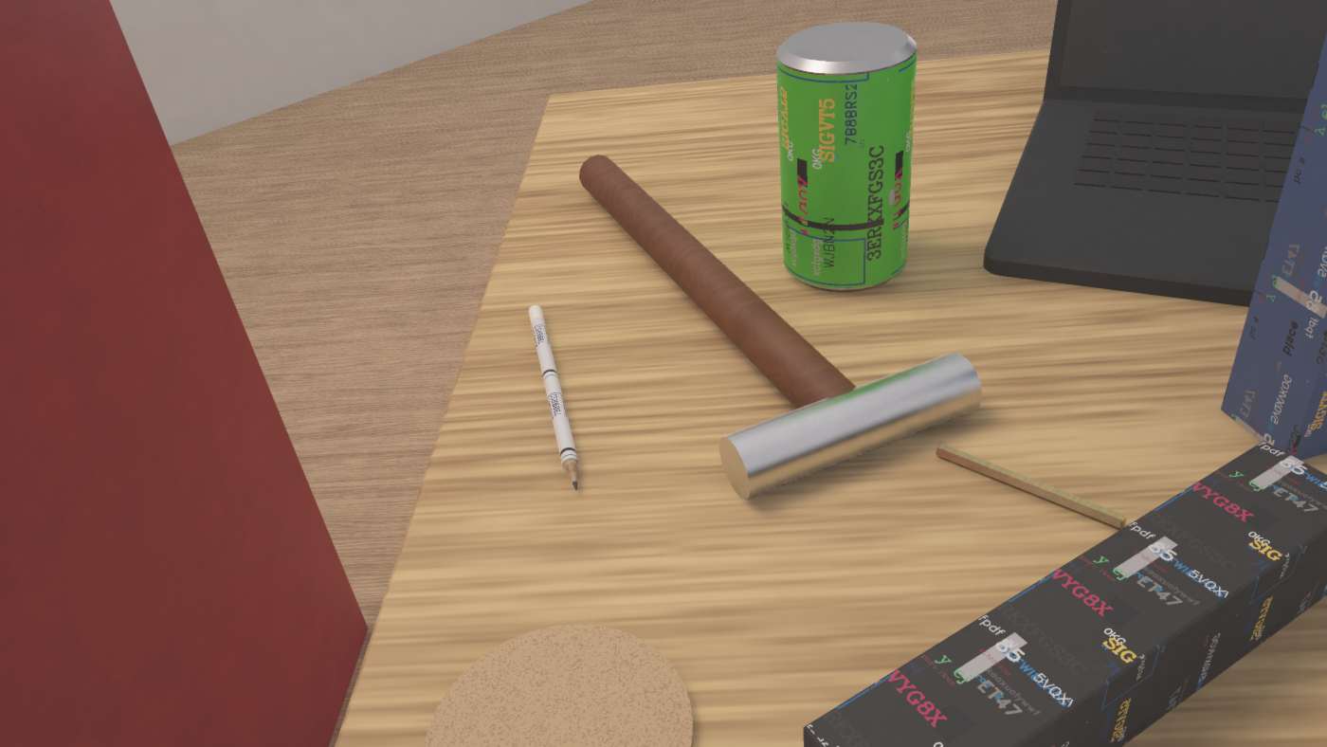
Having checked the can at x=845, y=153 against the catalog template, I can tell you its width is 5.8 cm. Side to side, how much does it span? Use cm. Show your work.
Physical size = 5.8 cm, as given
There's nothing to calculate: the width is 5.8 cm.
